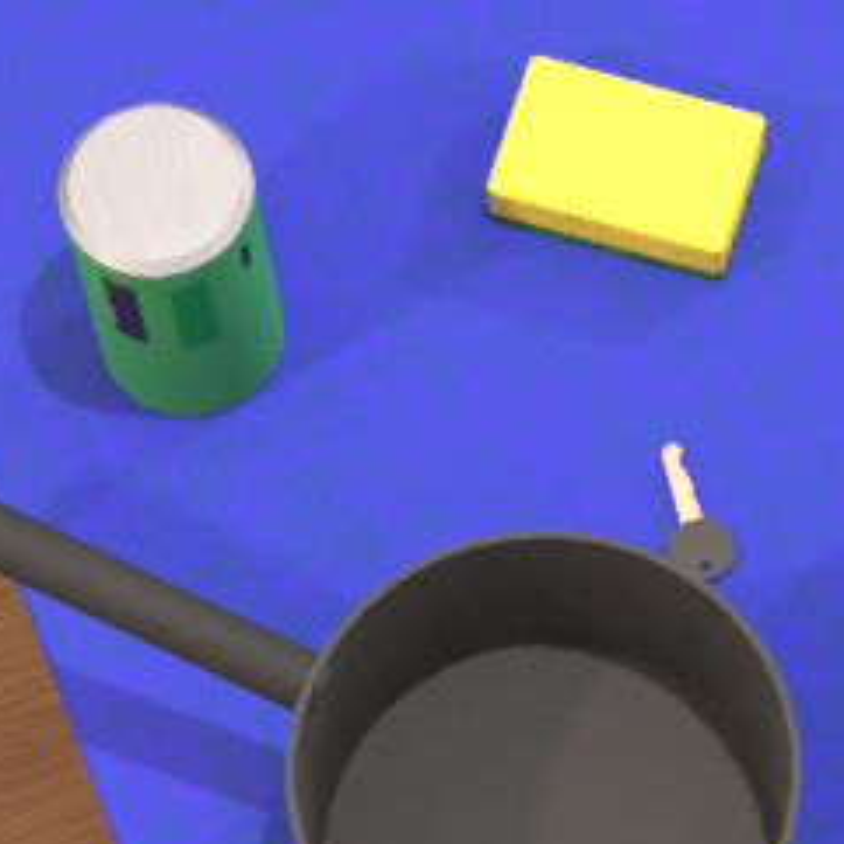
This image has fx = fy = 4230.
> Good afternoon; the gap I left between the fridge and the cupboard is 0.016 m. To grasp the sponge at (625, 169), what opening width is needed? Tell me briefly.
Just about 0.06 m.
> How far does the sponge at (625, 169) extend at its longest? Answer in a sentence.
I'd say 0.09 m.
